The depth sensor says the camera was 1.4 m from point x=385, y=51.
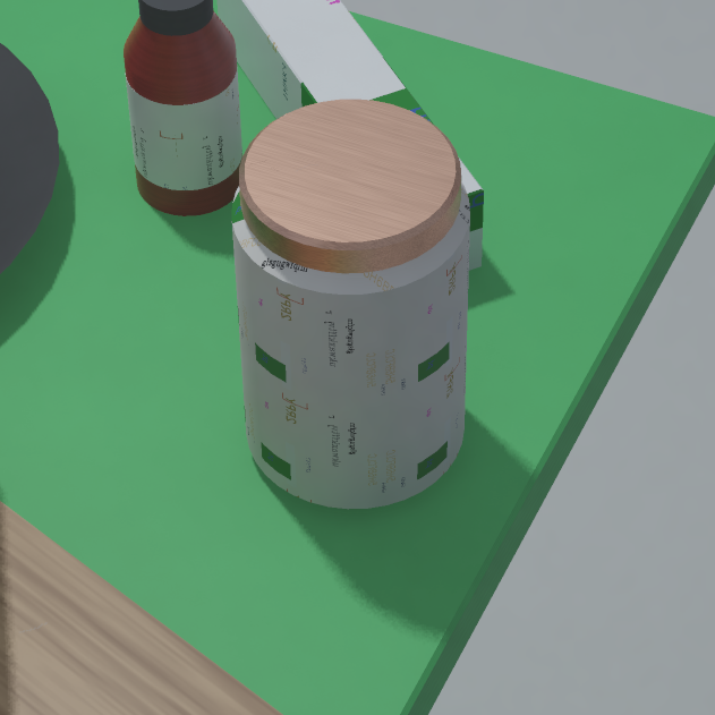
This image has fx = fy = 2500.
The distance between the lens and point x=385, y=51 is 1.4 m.
